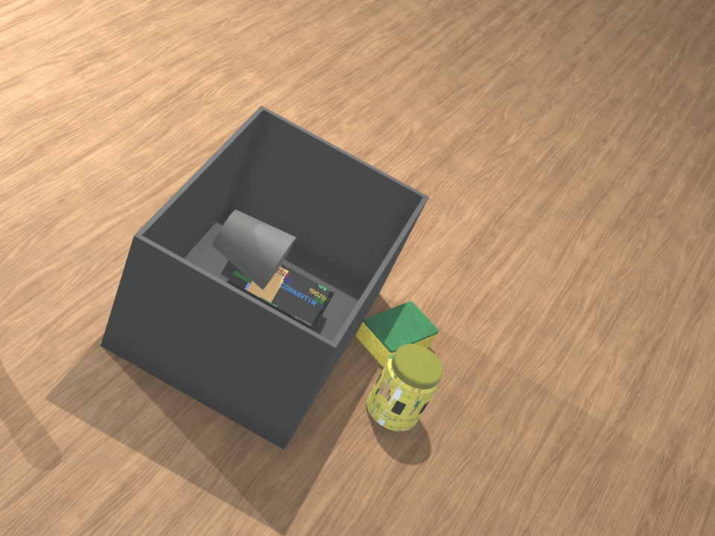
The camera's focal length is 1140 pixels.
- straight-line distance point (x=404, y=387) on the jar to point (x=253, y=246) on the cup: 0.3m
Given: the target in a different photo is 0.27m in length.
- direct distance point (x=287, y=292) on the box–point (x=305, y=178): 0.22m
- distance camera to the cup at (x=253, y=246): 1.62m
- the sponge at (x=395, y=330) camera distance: 1.79m
